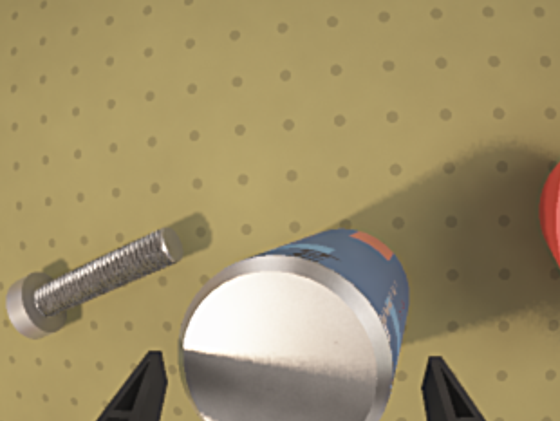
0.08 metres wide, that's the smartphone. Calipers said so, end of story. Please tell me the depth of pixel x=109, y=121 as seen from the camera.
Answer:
0.3 metres.
